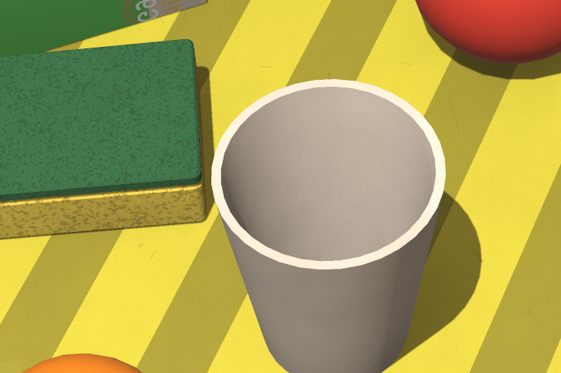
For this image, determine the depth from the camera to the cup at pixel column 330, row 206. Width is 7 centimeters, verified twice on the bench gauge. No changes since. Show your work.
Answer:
Real size = 7.0 cm (as stated)
Edge pixels: (216, 203), (427, 255)
Size in pixels = √((427 - 216)² + (255 - 203)²) = 217 px
Focal length ≈ 1980 px
Depth = focal length · real size / size in pixels = 1980 · 7.0 / 217 = 63.9 cm
